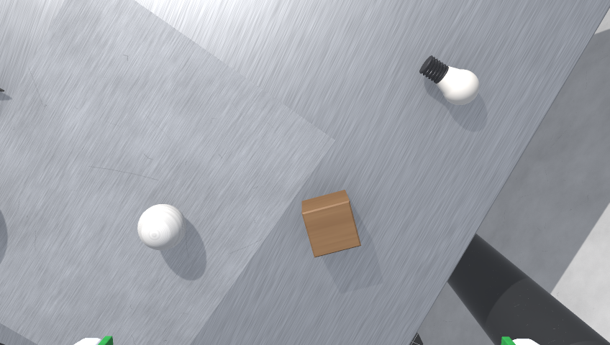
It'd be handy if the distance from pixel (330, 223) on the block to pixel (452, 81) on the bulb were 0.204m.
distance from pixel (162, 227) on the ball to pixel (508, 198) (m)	0.701
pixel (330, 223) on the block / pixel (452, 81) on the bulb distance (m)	0.15
